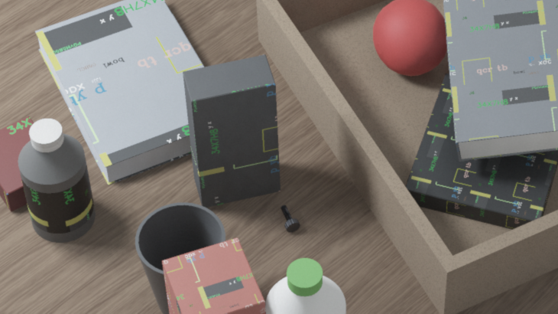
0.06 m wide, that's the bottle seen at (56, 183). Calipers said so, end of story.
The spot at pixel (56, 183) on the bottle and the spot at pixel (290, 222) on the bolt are 0.23 m apart.
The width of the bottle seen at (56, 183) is 0.06 m.
